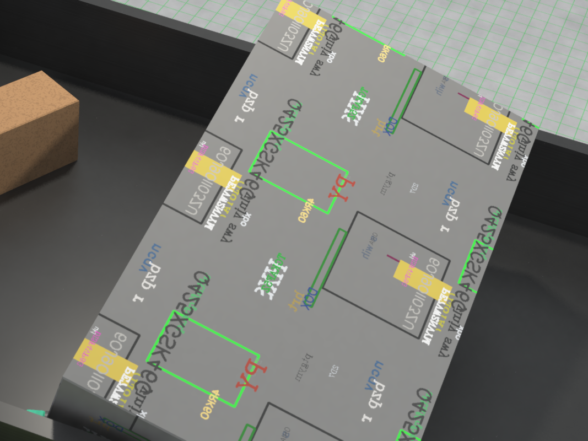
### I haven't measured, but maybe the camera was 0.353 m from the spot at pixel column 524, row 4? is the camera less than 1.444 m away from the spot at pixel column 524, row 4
no

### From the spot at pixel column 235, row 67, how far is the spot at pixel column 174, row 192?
0.255 m

